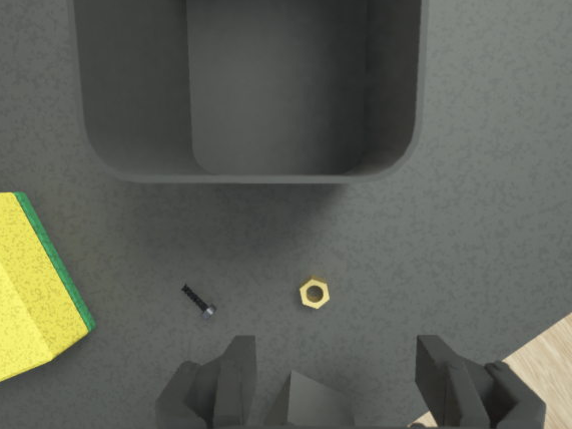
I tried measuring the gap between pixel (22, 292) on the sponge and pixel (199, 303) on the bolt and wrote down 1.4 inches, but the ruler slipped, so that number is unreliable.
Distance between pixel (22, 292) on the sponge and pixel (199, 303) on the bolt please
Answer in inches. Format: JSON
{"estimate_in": 3.5}

